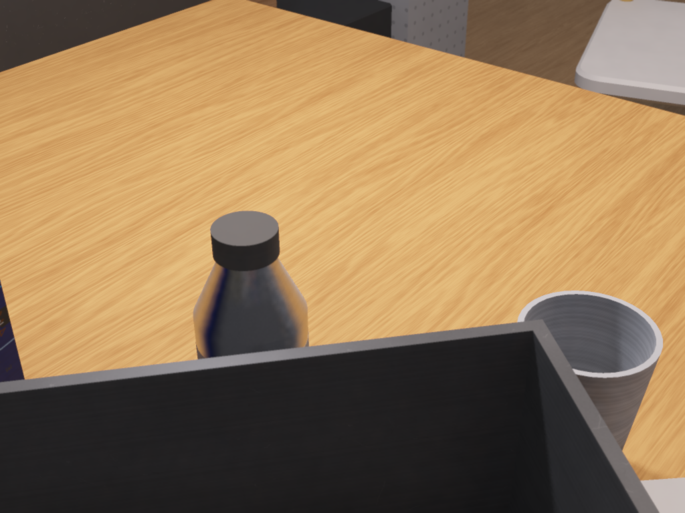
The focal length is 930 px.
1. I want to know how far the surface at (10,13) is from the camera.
Looks like 94 centimeters.
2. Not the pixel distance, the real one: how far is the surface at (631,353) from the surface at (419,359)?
13.3 centimeters or so.
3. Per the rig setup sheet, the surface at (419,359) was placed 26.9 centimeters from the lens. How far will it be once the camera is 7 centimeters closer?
That would be 19.9 centimeters.
